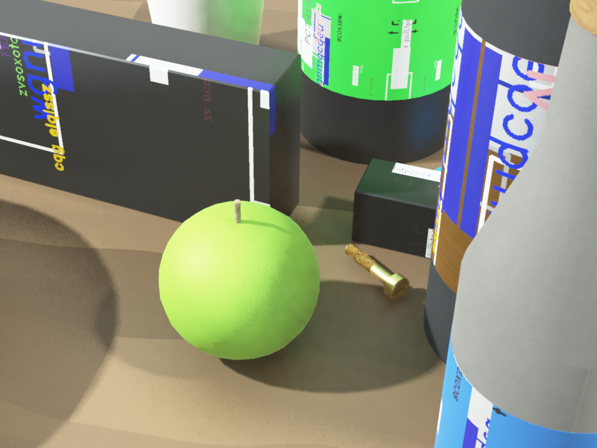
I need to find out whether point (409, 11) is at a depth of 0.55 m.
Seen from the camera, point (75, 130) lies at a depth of 0.5 m.
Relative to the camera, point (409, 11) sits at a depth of 0.49 m.
